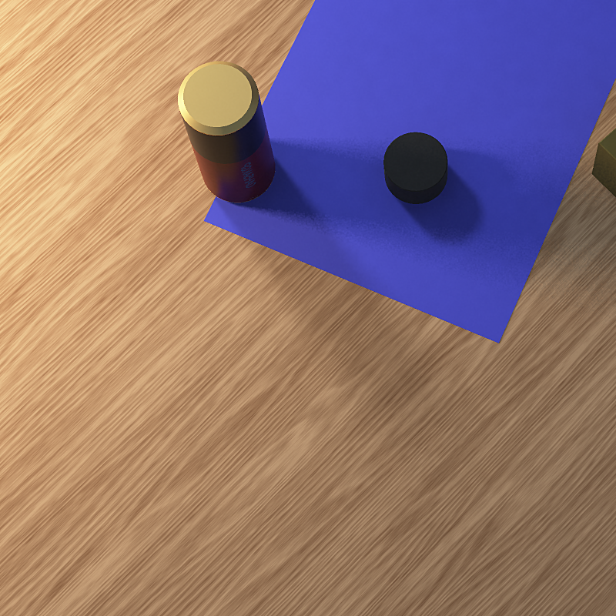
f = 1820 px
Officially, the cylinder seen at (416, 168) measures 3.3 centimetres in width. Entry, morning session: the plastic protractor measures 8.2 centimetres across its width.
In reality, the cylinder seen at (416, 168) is 3.3 centimetres wide.
